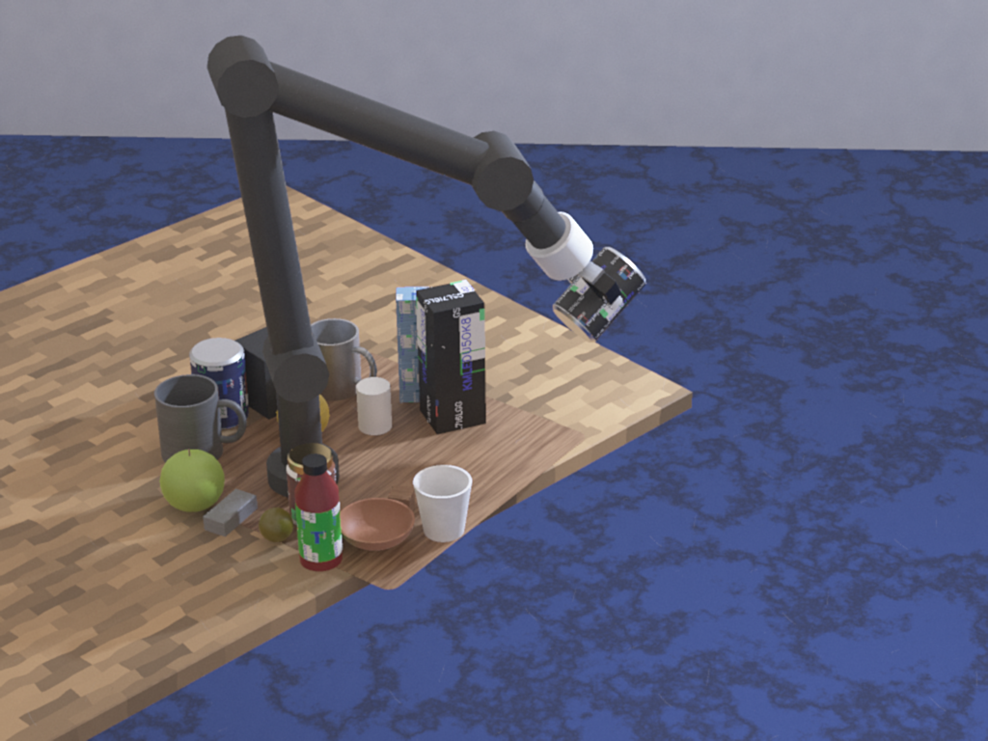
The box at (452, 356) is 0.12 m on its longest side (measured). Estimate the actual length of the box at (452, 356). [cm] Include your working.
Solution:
True size ≈ 12.0 cm (from the question)
Answer: 12.0 cm
